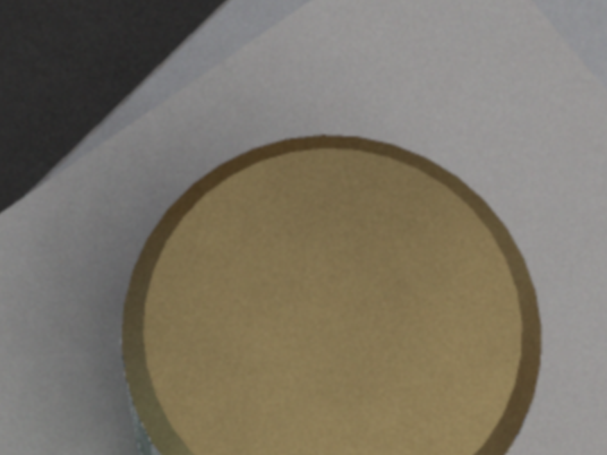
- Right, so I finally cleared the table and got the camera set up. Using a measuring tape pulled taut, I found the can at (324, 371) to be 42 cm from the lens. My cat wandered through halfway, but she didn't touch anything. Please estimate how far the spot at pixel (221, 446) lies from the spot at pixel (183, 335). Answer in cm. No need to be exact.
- about 2 cm
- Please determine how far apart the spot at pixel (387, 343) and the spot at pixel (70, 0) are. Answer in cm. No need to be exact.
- about 143 cm
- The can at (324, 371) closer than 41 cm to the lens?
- nope
